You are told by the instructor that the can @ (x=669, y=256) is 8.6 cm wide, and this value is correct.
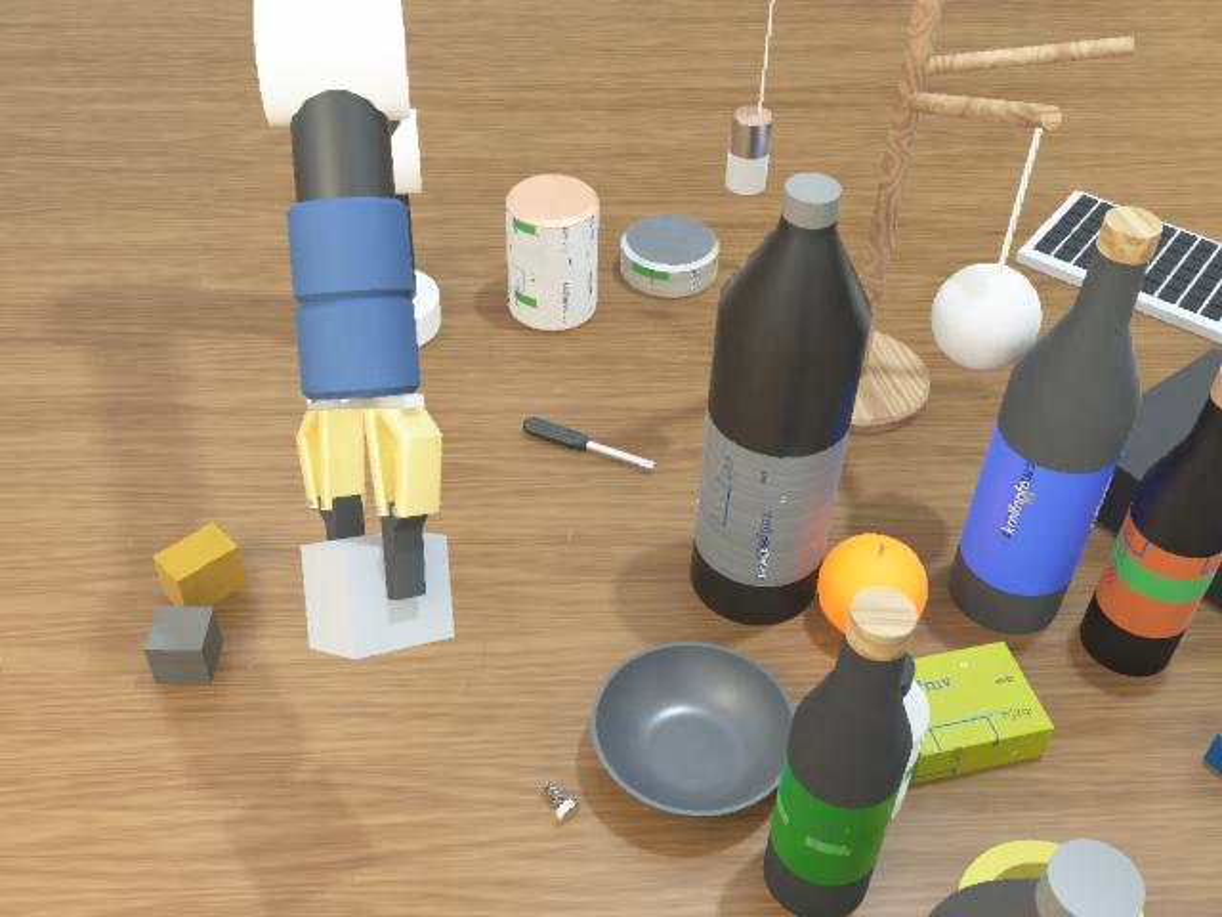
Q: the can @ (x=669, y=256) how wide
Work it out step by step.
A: Physical size = 8.6 cm (from the question)
Answer: 8.6 cm
